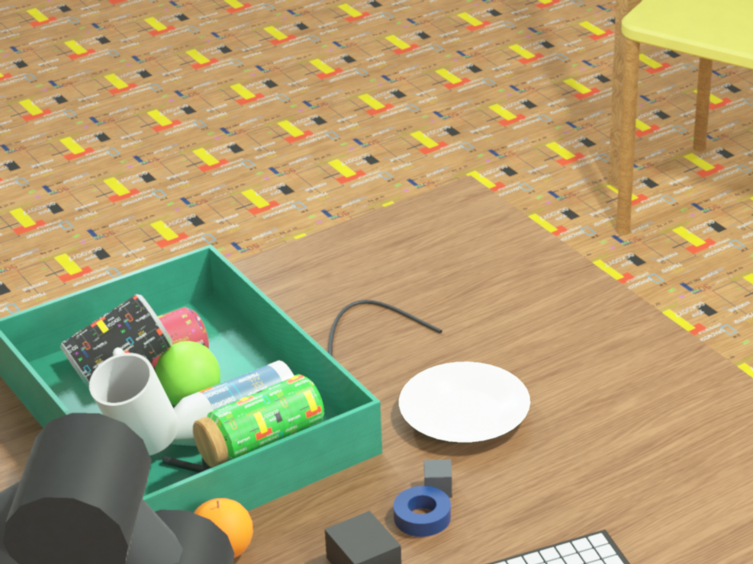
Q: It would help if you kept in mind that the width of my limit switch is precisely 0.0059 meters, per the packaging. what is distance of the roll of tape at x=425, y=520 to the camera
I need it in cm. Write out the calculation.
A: Actual span ≈ 6.2 cm
Edges: (394, 511), (450, 511)
Span in the image = 450 - 394 = 56 px
Focal length ≈ 1890 px
Depth = focal length · actual span / span in the image = 1890 · 6.2 / 56 = 209.2 cm
